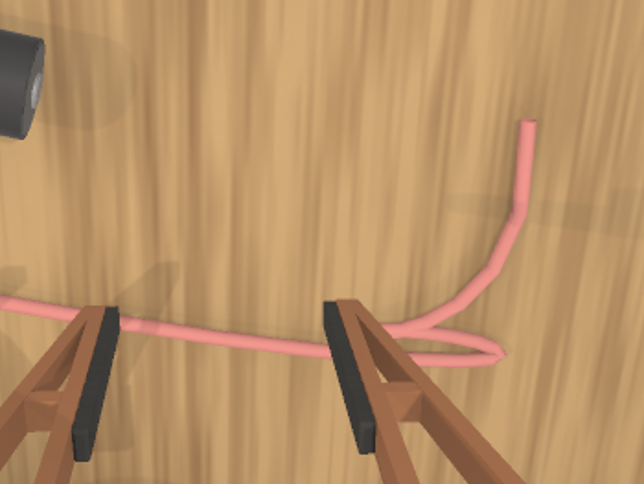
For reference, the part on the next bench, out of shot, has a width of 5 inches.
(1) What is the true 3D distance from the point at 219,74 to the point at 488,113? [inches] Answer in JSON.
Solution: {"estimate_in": 3}
